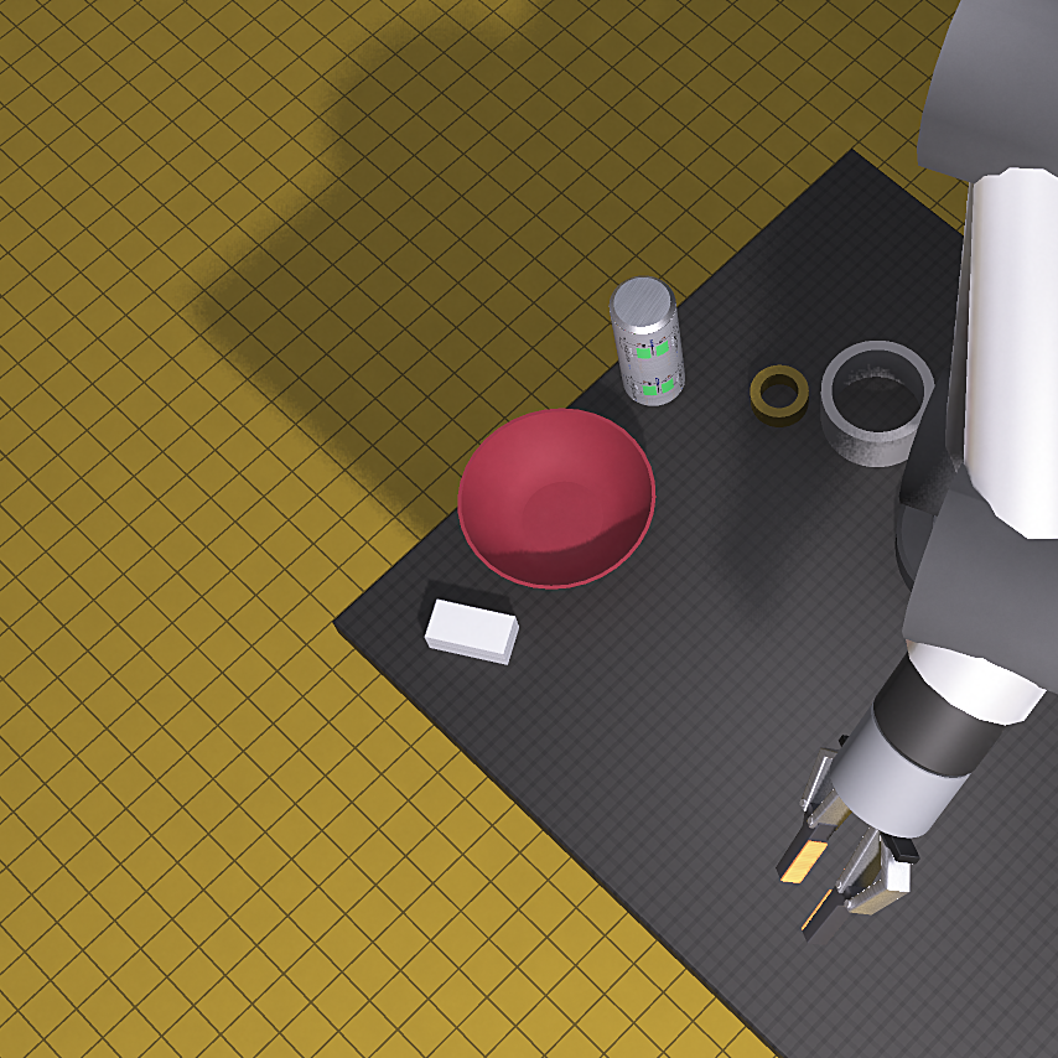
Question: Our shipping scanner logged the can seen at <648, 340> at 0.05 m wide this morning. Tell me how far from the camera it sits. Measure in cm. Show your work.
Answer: Real size ≈ 5.0 cm, as given
Edge pixels: (616, 344), (679, 337)
Apparent size = √((679 - 616)² + (344 - 337)²) = 63 px
Focal length ≈ 2100 px
Distance from the camera = focal length · real size / apparent size = 2100 · 5.0 / 63 = 166.7 cm
